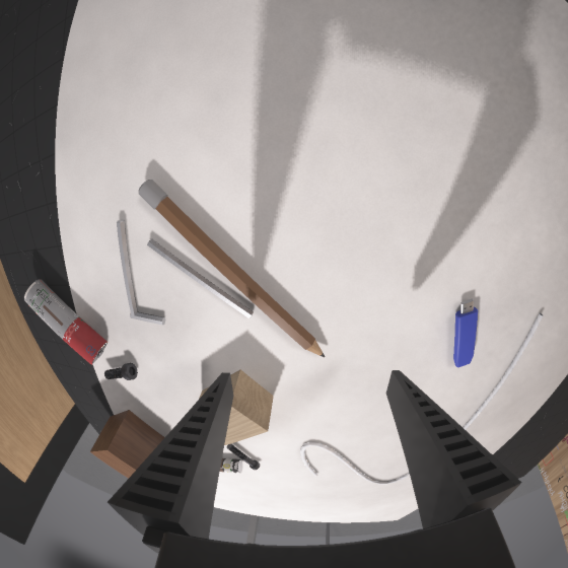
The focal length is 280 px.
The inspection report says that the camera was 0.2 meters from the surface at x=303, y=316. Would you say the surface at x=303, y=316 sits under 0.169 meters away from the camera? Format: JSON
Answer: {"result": false}
